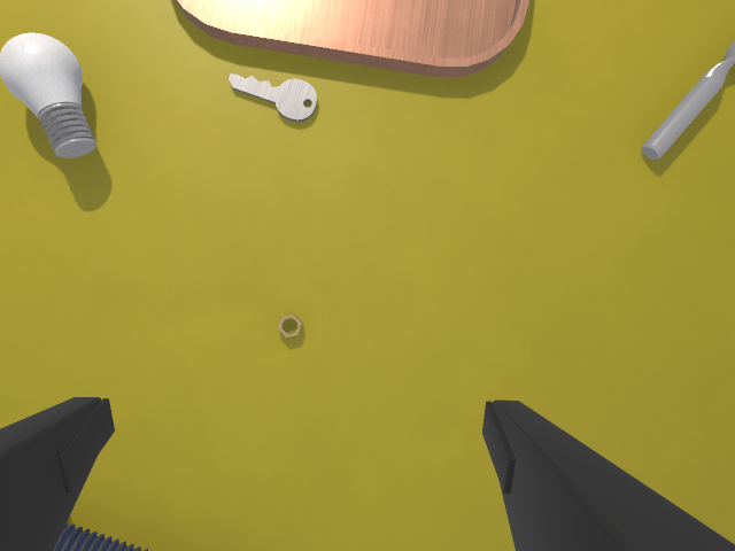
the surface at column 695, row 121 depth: 24.9 cm.
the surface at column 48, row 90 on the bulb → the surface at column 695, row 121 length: 29.2 cm.
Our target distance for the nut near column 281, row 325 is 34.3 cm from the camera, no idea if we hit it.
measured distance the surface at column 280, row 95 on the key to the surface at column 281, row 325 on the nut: 10.4 cm.
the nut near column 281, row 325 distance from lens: 22.6 cm.
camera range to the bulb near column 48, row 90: 20.3 cm.
